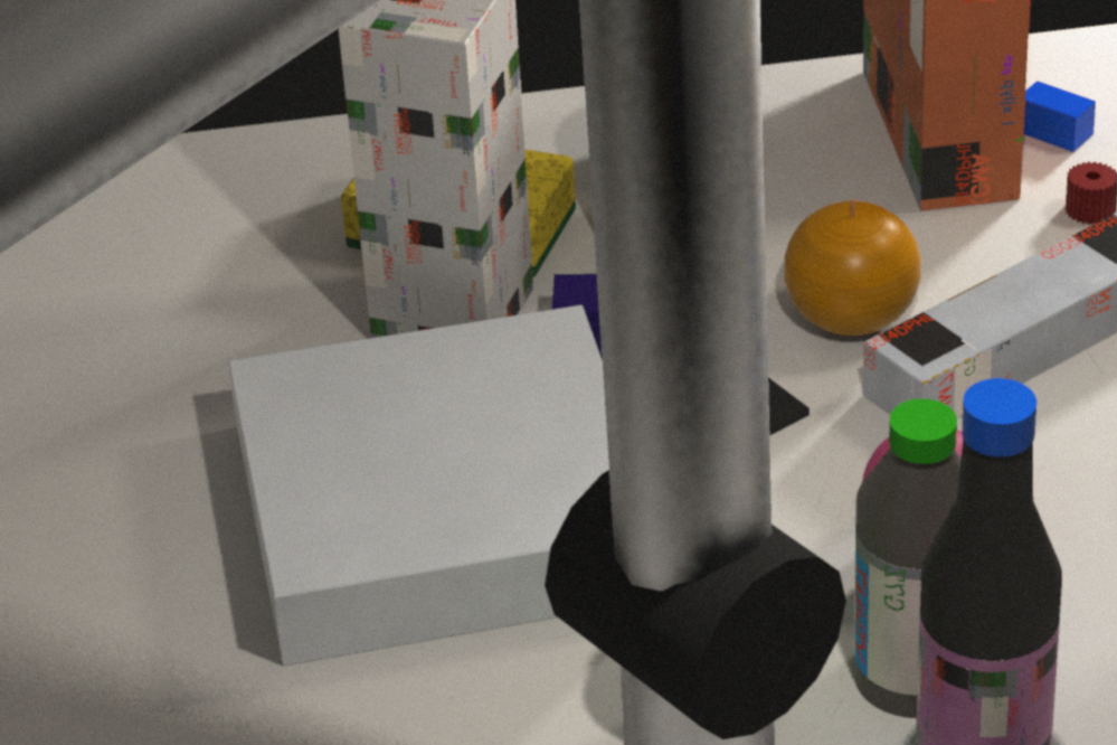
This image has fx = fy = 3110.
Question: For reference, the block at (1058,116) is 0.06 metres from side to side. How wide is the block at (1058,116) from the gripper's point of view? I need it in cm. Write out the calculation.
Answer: Actual size ≈ 6.0 cm (your figure)
Answer: 6.0 cm
